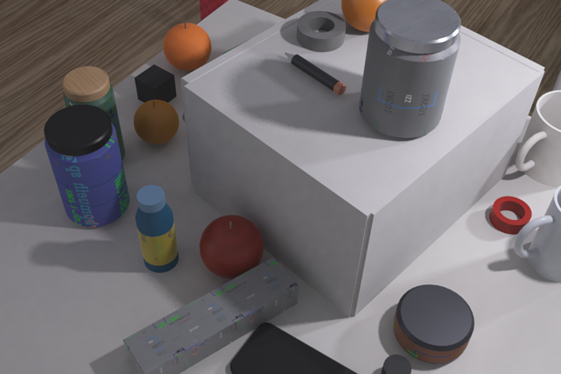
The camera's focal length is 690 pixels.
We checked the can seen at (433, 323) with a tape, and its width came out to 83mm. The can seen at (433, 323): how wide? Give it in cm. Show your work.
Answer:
Real size ≈ 8.3 cm (your figure)
No estimate is needed, so the answer is 8.3 cm.
